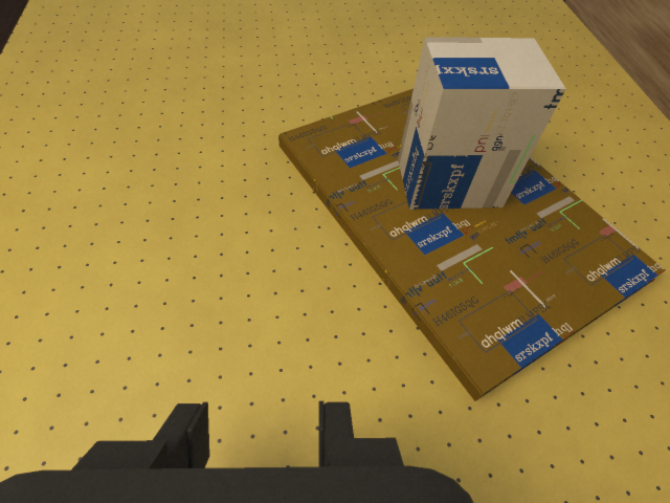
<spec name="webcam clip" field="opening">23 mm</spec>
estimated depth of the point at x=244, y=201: 300 mm.
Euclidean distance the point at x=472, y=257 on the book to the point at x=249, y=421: 156 mm.
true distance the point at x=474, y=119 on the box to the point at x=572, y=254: 109 mm.
